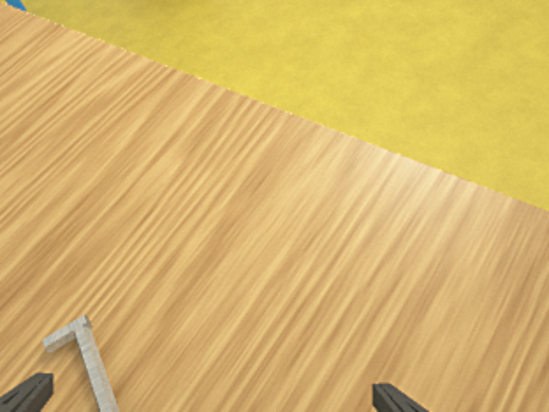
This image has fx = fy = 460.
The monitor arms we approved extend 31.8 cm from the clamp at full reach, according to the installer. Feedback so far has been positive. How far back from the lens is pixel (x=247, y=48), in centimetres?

131.1 centimeters

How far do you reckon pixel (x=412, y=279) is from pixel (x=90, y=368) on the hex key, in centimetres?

14.6 centimeters

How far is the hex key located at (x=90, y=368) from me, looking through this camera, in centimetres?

19.7 centimeters

